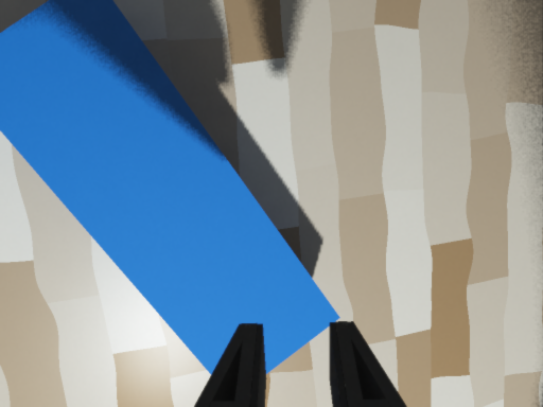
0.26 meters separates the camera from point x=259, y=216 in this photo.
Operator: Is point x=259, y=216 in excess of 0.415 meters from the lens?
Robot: nope
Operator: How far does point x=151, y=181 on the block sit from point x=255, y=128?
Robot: The direct distance between point x=151, y=181 on the block and point x=255, y=128 works out to 0.092 meters.
